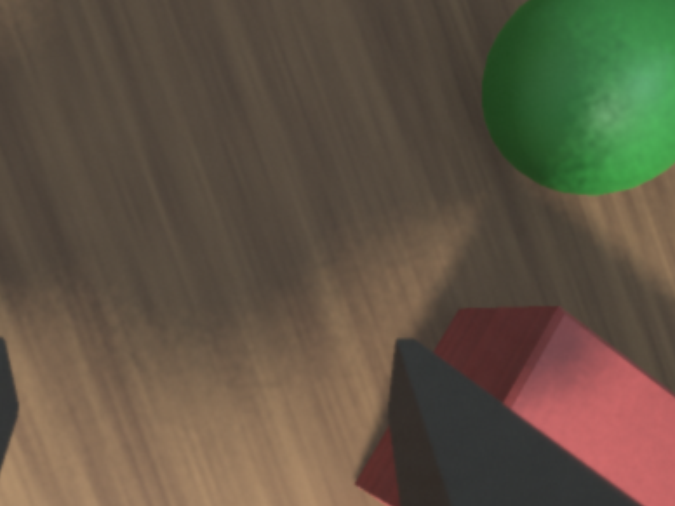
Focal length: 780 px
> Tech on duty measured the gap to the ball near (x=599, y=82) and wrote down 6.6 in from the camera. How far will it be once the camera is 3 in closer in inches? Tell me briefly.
Going by the figure you gave, it's 3.6 in.
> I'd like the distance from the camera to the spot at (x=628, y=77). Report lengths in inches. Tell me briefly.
Depth: 6.6 in.
